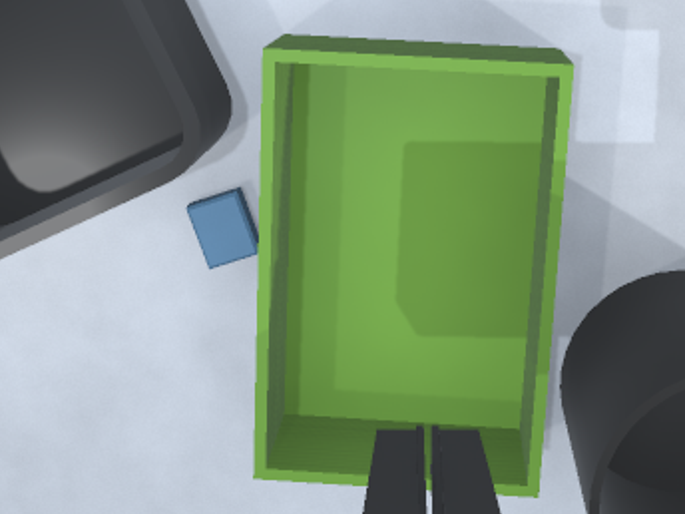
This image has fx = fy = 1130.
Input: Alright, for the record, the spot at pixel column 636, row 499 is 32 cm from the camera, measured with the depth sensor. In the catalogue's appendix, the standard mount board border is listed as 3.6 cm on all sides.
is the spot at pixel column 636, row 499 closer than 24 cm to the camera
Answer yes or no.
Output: No.
